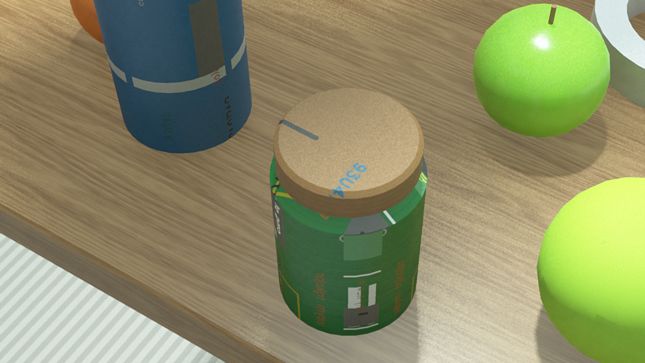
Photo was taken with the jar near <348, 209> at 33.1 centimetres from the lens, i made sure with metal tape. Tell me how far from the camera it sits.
33.1 centimetres
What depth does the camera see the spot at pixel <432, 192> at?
about 44.7 centimetres
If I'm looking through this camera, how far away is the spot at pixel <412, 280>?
about 38.7 centimetres
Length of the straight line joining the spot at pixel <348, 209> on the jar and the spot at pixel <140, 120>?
about 15.5 centimetres
